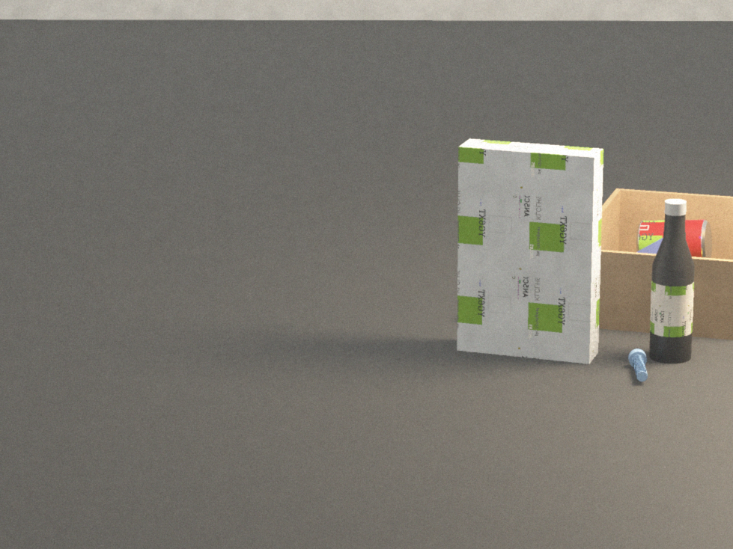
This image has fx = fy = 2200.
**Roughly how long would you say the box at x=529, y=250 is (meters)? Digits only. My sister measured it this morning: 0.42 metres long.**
0.42

